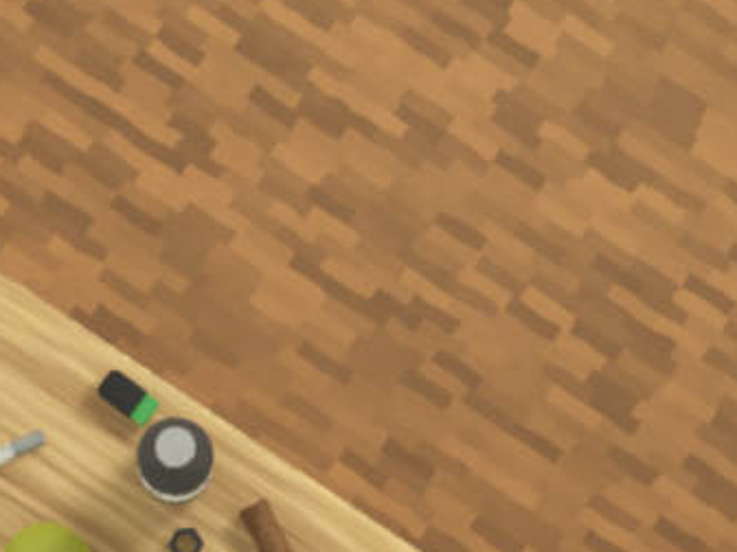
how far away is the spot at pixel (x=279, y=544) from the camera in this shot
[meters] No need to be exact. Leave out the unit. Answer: 2.7
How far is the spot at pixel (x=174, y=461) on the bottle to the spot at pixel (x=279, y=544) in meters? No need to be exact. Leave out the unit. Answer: 0.2
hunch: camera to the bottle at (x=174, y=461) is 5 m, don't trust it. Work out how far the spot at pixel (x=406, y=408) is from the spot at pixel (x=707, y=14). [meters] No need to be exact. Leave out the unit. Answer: 0.5
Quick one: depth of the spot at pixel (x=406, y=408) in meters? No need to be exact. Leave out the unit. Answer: 3.5
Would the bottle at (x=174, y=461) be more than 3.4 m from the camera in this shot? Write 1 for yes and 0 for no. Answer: 0
